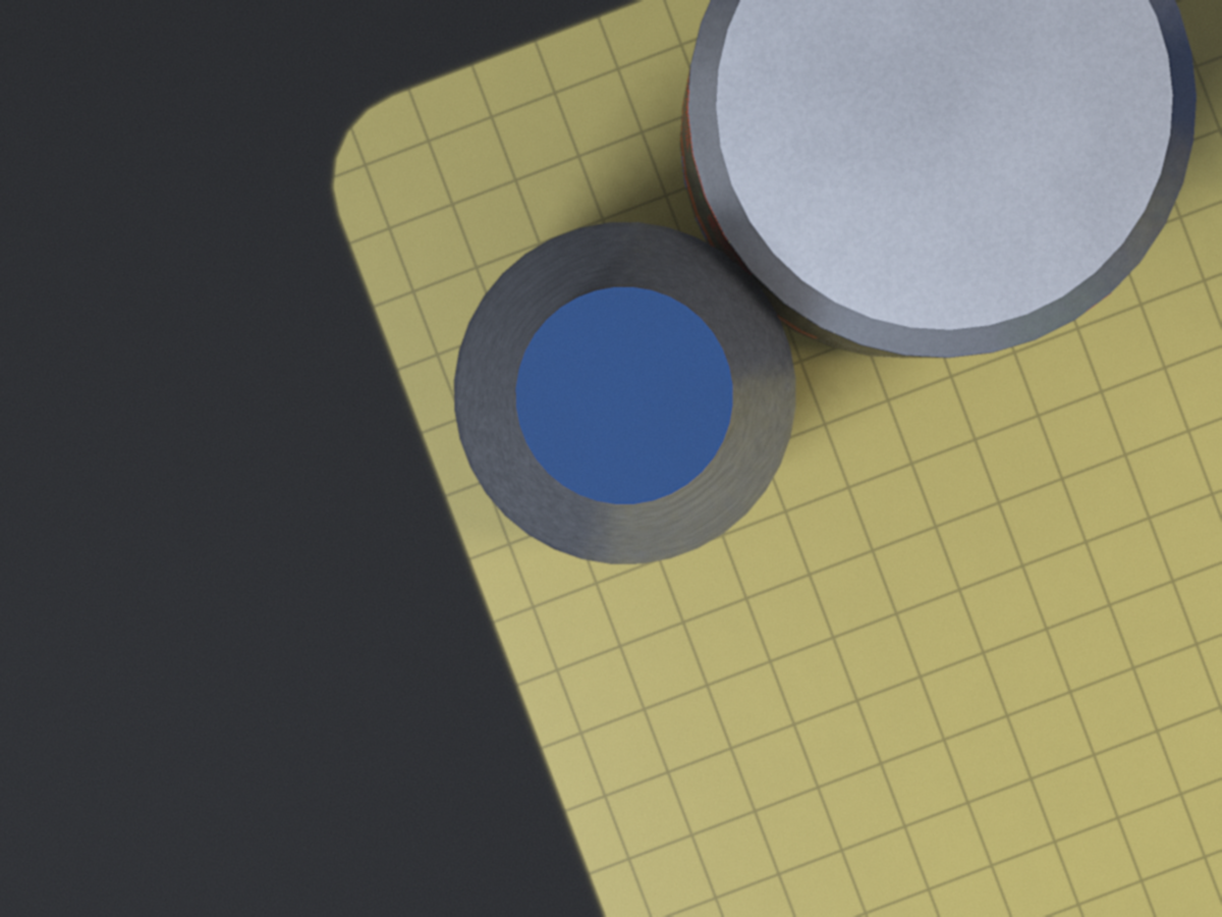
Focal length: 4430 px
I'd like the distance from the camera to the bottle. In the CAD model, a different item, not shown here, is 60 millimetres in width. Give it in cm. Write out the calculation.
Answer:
Physical size: about 5.0 cm
Edge pixels: (454, 393), (794, 393)
Size in the image = 794 - 454 = 340 px
Distance = focal length * physical size / size in the image = 4430 * 5.0 / 340 = 65.1 cm
